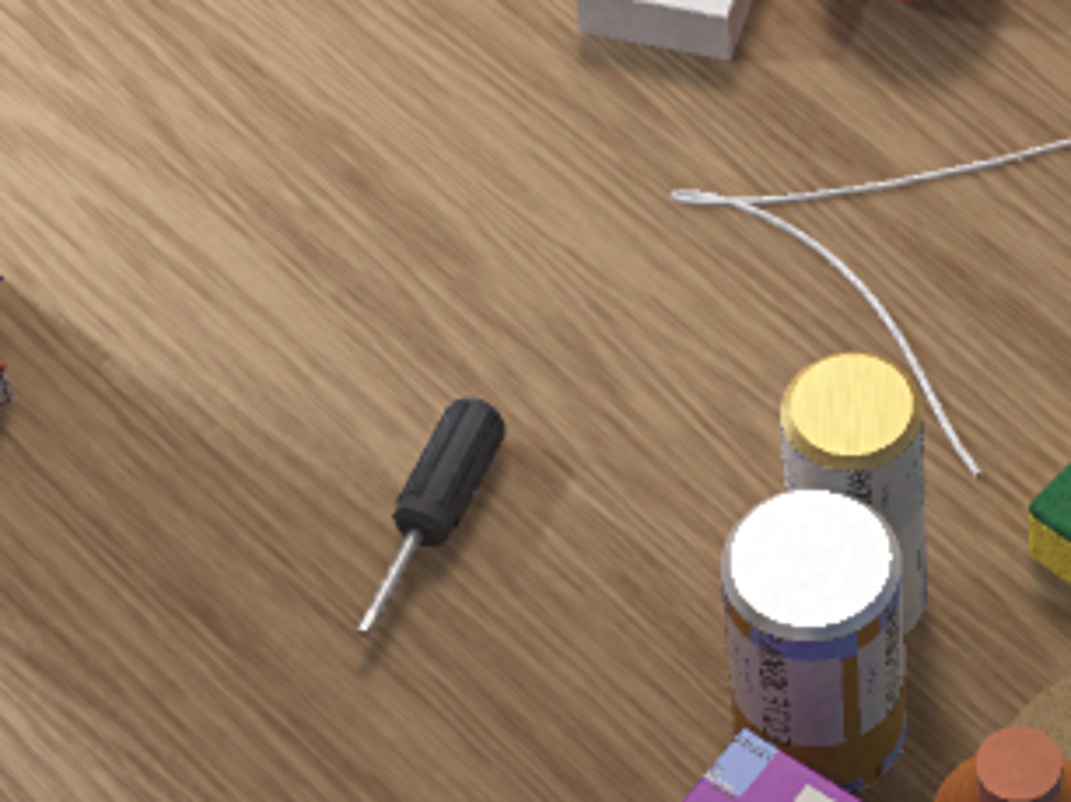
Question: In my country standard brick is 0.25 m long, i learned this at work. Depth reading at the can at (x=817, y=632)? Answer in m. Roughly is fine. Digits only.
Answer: 1.7

